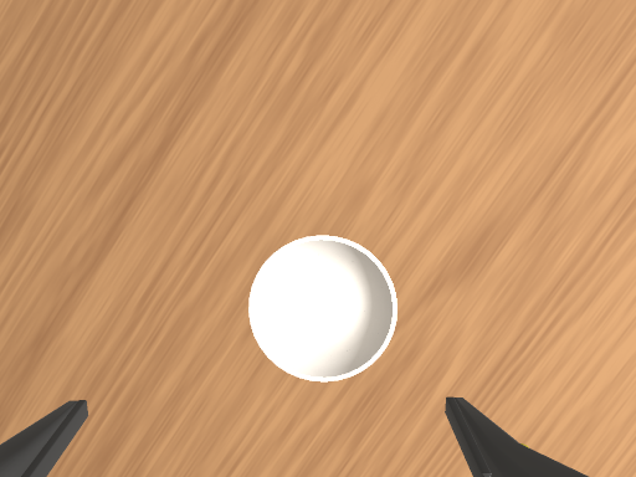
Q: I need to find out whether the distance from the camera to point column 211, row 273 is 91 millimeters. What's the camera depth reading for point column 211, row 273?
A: about 349 millimeters
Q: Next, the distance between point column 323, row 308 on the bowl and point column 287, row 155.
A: about 106 millimeters
